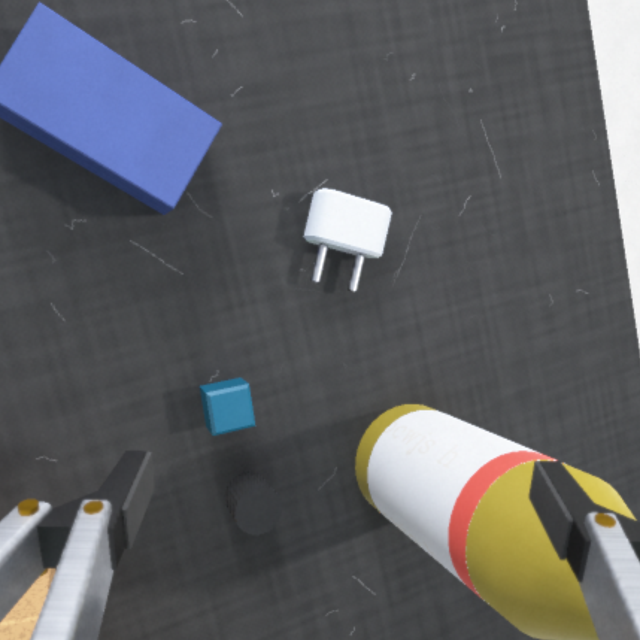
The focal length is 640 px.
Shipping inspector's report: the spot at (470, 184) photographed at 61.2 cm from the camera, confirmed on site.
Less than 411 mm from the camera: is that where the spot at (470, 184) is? no
